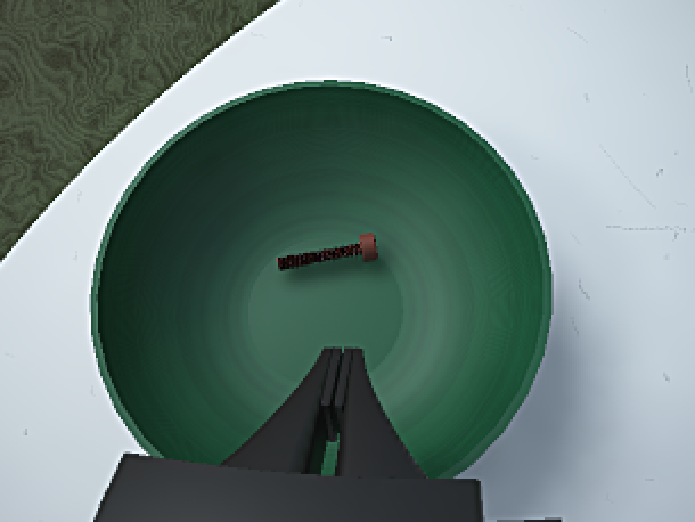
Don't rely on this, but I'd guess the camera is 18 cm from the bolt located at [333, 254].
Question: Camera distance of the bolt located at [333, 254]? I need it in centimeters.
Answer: Roughly 20.9 cm.

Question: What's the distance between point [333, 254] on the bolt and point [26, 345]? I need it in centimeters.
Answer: Roughly 15.5 cm.

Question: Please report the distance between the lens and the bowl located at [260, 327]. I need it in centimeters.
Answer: Roughly 20.7 cm.

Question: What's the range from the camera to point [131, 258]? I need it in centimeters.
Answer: Roughly 18.9 cm.

